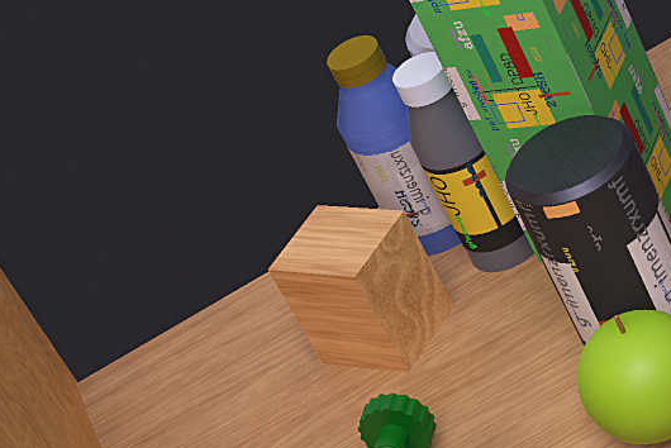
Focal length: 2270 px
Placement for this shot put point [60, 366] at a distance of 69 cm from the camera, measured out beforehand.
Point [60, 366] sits 69 cm from the camera.
